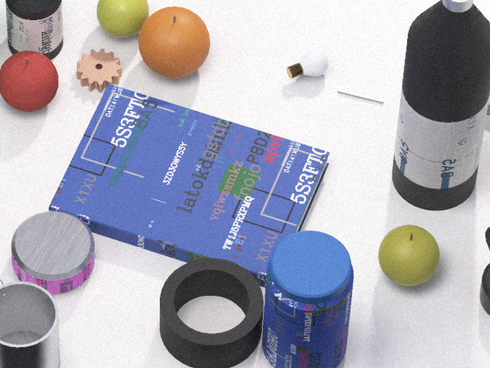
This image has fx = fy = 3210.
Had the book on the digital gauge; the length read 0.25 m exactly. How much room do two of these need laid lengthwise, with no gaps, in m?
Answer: 0.5 m
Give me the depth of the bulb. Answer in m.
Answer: 3.4 m
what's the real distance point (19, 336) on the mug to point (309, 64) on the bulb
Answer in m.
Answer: 0.44 m
